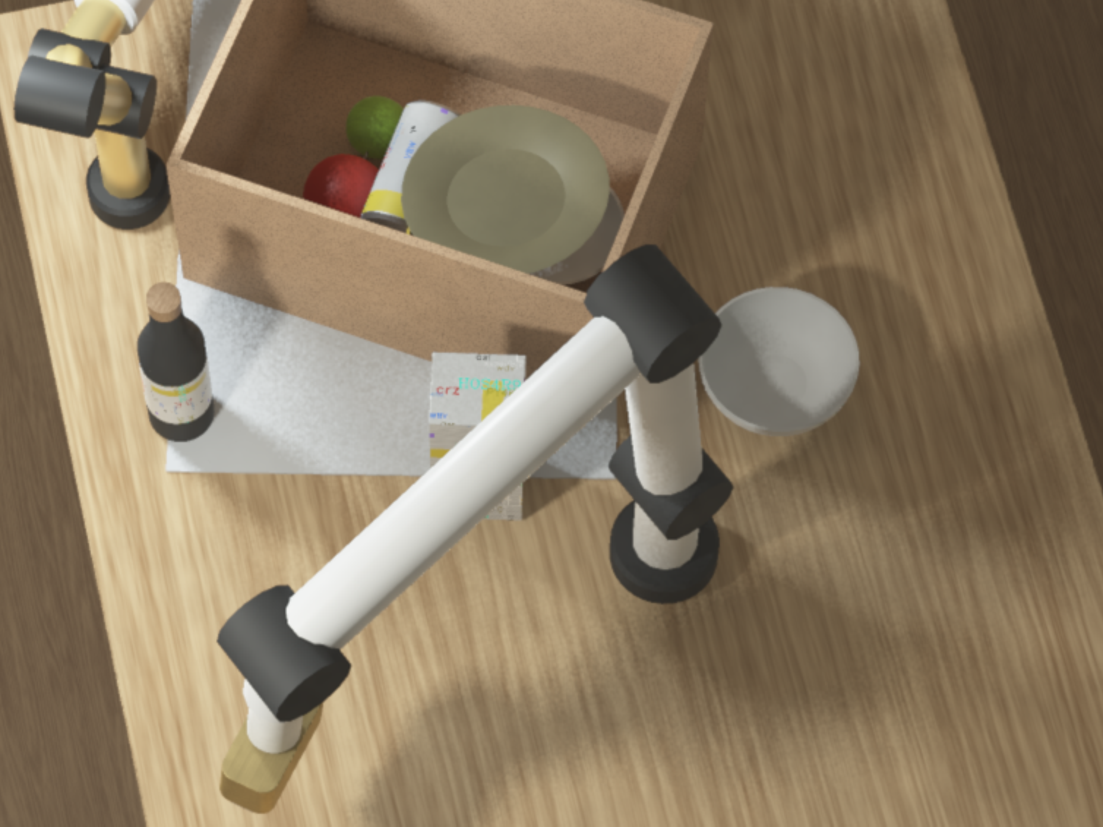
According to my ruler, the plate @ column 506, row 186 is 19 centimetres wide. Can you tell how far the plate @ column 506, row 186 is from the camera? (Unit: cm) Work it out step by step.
Physical size = 19.0 cm (given)
Opposite edges: (416, 152), (603, 214)
Size in pixels = sqrt((603 - 416)^2 + (214 - 152)^2) = 197 px
Focal length: about 4250 px
Distance = focal length * physical size / size in pixels = 4250 * 19.0 / 197 = 409.9 cm
